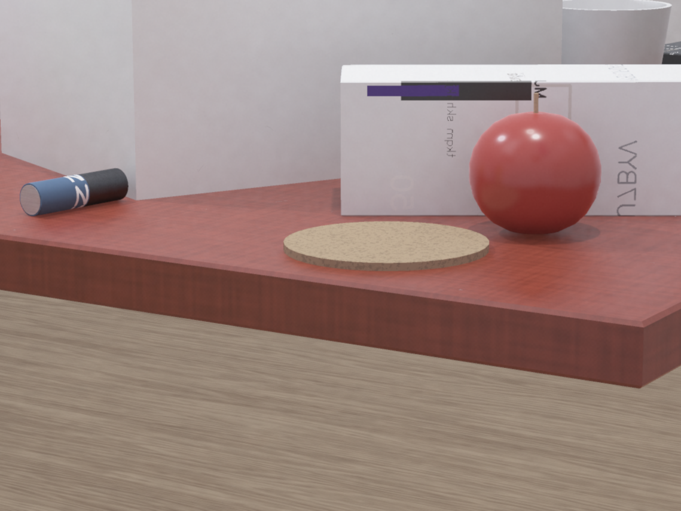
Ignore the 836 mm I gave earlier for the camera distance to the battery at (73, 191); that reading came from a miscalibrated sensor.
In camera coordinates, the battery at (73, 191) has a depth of 1131 mm.
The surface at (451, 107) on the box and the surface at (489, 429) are 2715 mm apart.
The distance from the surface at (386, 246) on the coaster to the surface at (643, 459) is 2653 mm.
